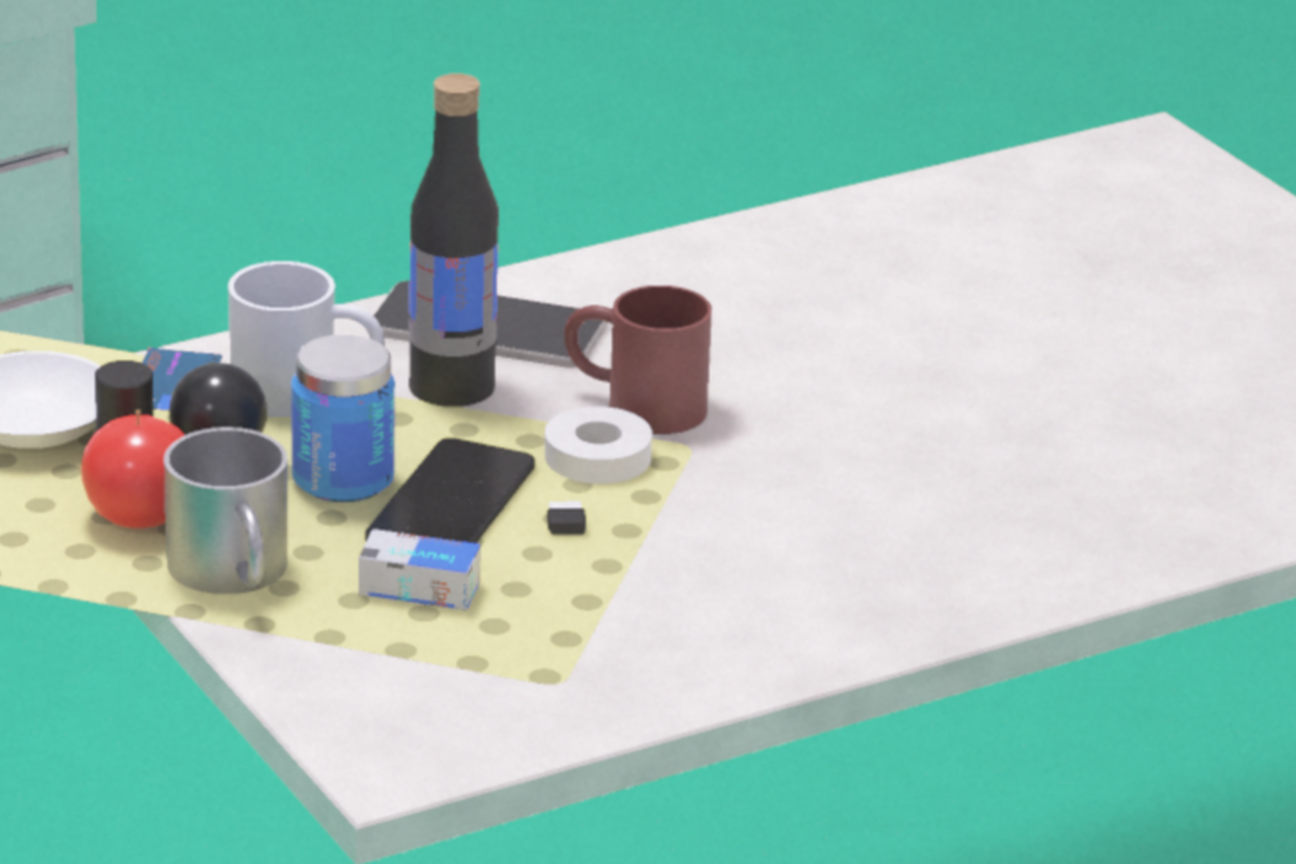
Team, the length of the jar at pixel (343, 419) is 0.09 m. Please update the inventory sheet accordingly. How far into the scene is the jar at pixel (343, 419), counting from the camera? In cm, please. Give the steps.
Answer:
Physical size ≈ 9.0 cm (from the question)
Edges: (344, 335), (344, 501)
Apparent size = 501 - 335 = 166 px
Focal length ≈ 4510 px
Distance = focal length * physical size / apparent size = 4510 * 9.0 / 166 = 244.5 cm
